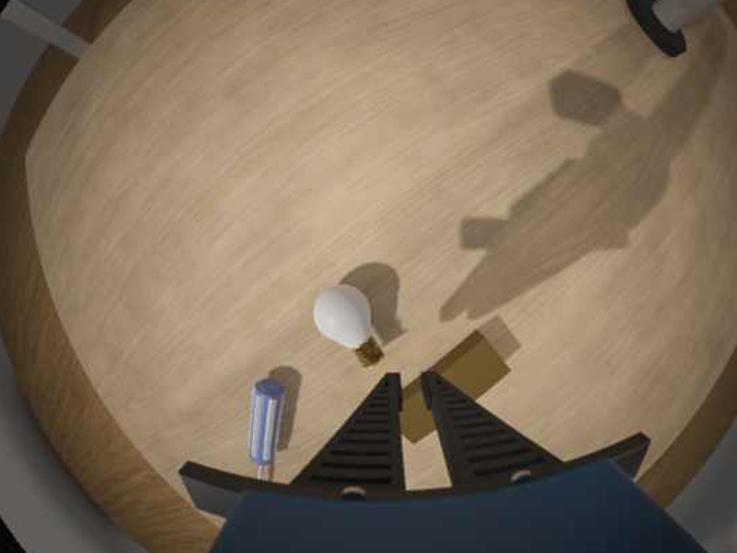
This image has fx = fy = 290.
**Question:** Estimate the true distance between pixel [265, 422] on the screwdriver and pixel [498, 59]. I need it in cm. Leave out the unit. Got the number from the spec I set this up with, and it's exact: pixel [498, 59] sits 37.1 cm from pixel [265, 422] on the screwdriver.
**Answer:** 37.1

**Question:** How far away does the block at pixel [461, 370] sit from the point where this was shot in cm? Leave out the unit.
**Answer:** 19.6

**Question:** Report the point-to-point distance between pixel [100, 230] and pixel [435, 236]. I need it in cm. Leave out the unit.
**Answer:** 35.5

